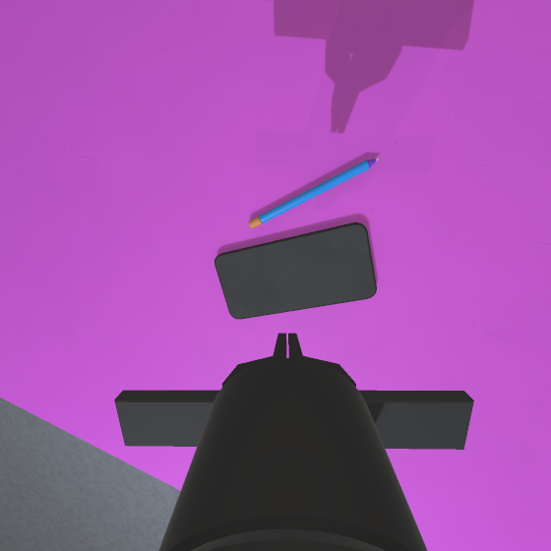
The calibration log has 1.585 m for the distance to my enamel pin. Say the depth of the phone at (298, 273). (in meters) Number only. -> 0.24
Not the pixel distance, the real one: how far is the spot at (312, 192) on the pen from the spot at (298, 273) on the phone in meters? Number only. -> 0.074
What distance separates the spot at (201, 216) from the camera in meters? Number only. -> 0.251
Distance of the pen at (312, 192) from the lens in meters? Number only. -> 0.219
